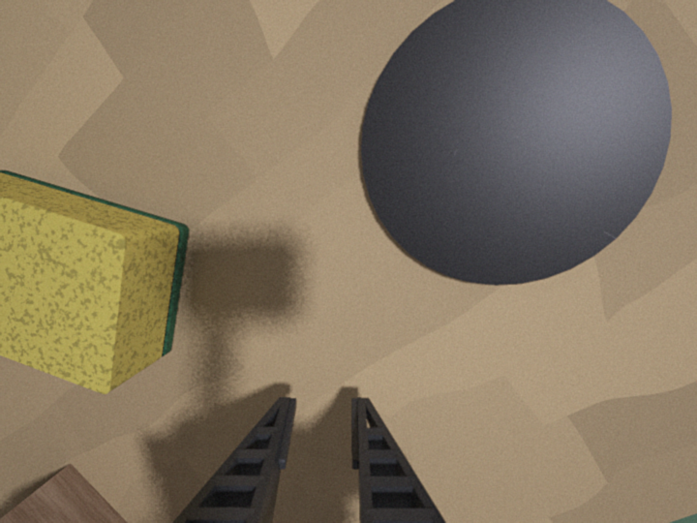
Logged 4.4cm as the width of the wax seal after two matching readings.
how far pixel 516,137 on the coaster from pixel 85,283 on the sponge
About 15.7cm
